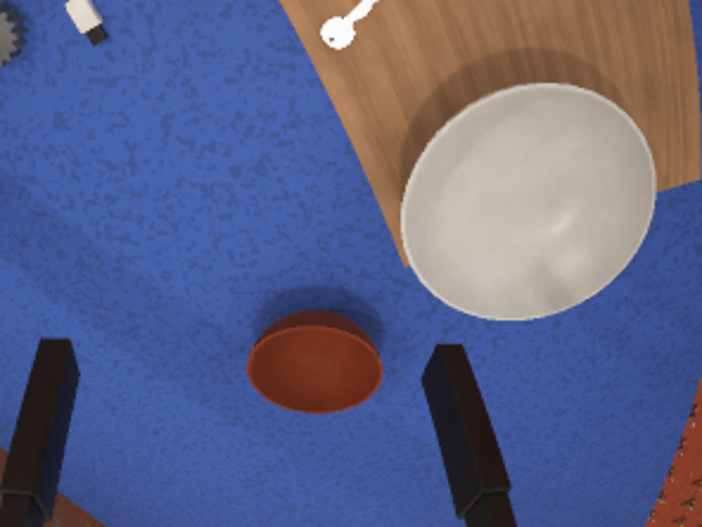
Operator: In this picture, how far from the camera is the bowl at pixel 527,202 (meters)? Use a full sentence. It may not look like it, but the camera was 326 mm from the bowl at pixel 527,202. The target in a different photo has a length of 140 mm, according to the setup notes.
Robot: The depth of the bowl at pixel 527,202 is 0.326m.
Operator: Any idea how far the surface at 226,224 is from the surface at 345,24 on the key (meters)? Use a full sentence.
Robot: The 3D distance between the surface at 345,24 on the key and the surface at 226,224 comes to 0.151m.
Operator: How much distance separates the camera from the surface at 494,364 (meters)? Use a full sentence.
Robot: The distance from the camera to the surface at 494,364 is 0.427m.
